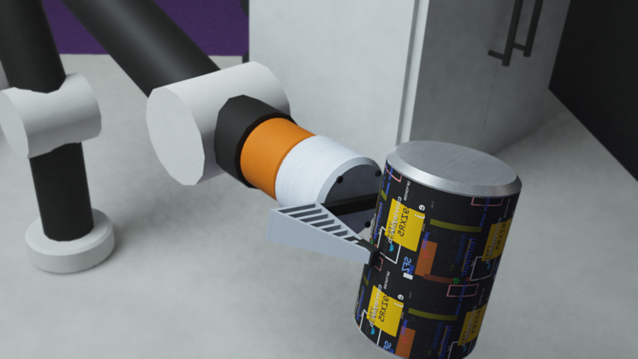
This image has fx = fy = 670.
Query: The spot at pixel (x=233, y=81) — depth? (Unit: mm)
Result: 518 mm
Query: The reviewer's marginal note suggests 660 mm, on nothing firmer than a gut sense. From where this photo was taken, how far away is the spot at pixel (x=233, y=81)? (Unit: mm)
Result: 518 mm
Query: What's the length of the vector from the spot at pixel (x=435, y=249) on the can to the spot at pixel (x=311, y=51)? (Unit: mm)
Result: 693 mm
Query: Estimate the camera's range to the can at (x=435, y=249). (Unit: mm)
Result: 342 mm
